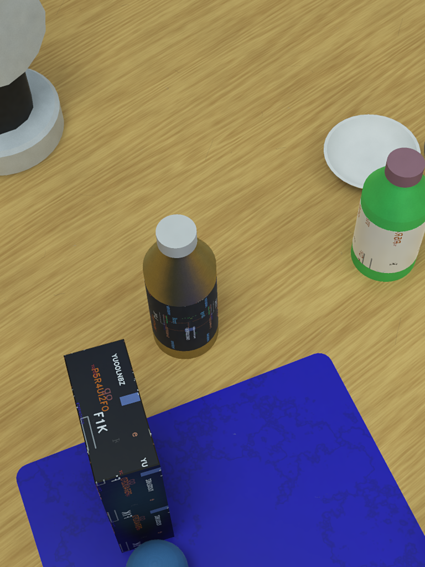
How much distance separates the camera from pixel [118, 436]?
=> 0.59 m or so.
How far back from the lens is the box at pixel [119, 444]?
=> That's 0.587 m.
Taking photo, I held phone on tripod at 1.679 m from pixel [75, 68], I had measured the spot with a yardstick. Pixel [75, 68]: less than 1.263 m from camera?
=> nope
